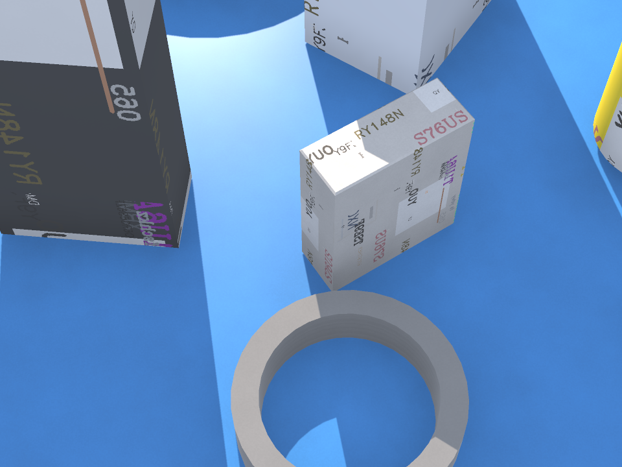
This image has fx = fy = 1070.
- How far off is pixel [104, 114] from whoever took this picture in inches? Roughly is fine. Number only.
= 17
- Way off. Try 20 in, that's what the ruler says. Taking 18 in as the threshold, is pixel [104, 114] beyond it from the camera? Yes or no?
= Yes.
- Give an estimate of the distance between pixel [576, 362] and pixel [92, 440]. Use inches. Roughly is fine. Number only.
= 10
